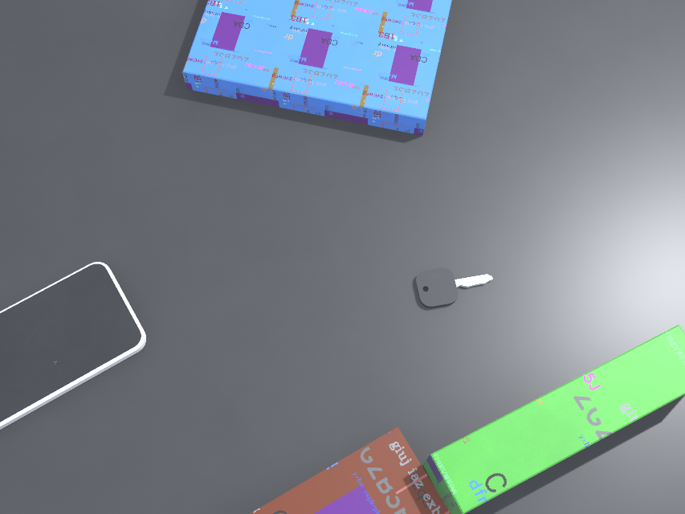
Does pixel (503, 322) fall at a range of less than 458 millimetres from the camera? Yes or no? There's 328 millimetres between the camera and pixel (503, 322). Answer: yes
